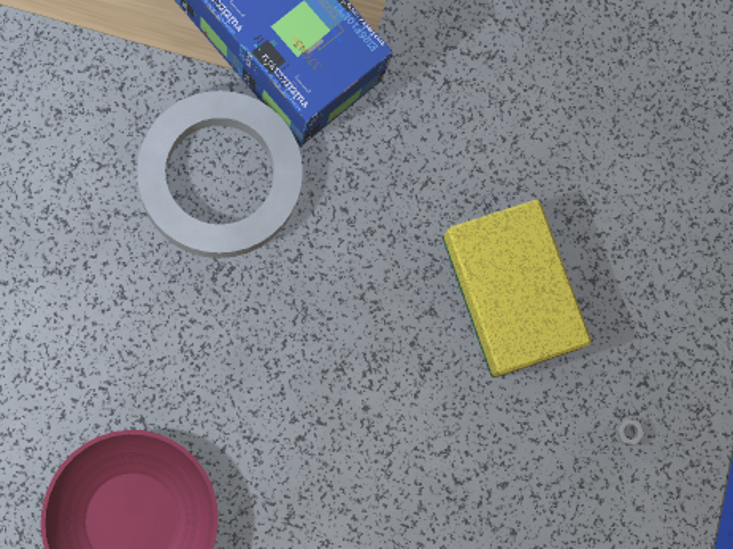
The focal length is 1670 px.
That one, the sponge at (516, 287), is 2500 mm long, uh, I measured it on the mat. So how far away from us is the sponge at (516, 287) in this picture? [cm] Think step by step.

2500 mm can't be right, so I'll go by the picture.
True size ≈ 10.6 cm
Edge pixels: (490, 214), (542, 361)
Size in the image = √((542 − 490)² + (361 − 214)²) = 156 px
Depth = focal length × true size ÷ size in the image = 1670 × 10.6 ÷ 156 = 113.5 cm
